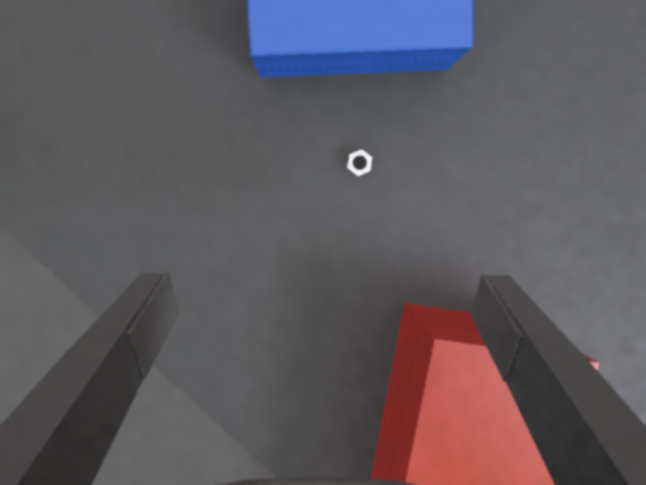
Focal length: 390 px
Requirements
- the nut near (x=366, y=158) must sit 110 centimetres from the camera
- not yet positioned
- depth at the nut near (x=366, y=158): 16.9 centimetres.
